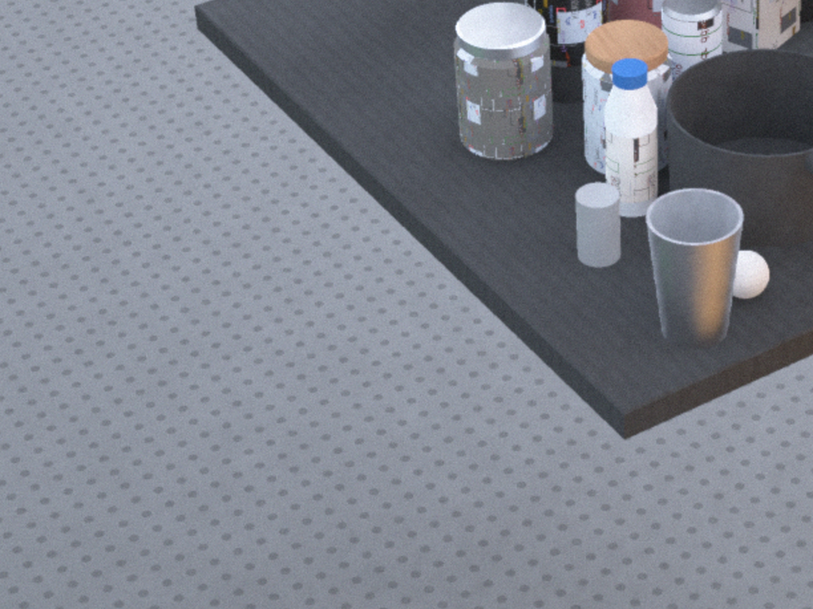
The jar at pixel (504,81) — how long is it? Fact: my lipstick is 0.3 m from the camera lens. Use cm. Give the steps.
Depth ≈ 218.9 cm
Edge pixels: (500, 2), (506, 159)
Apparent size = √((506 - 500)² + (159 - 2)²) = 157 px
Focal length ≈ 2460 px
True size = depth · apparent size / focal length = 218.9 · 157 / 2460 = 14.0 cm
